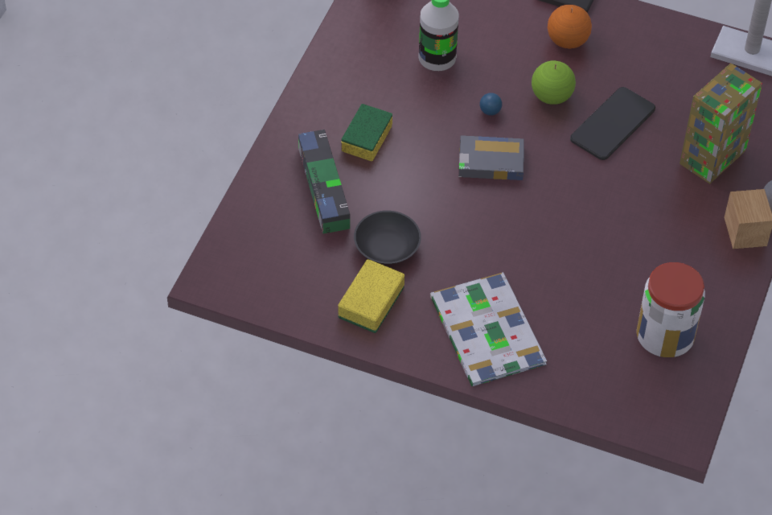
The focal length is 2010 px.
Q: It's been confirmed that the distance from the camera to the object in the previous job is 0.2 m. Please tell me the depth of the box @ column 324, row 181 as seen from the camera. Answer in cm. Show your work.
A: Physical size ~ 5.1 cm
Edge pixels: (309, 185), (339, 177)
Apparent size = sqrt((339 - 309)**2 + (185 - 177)**2) = 31 px
Distance = focal length * physical size / apparent size = 2010 * 5.1 / 31 = 330.7 cm
